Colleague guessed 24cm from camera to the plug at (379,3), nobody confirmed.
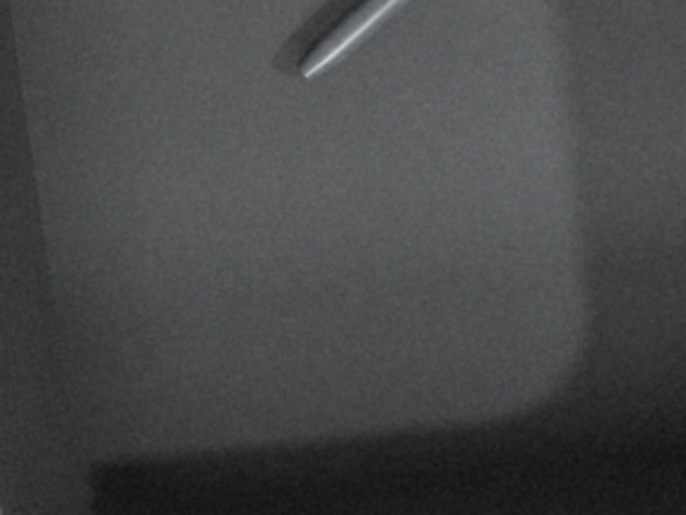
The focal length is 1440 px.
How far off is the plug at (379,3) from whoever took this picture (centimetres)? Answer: 28.7
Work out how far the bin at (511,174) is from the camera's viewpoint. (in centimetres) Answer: 29.9
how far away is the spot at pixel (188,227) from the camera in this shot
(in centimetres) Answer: 30.6
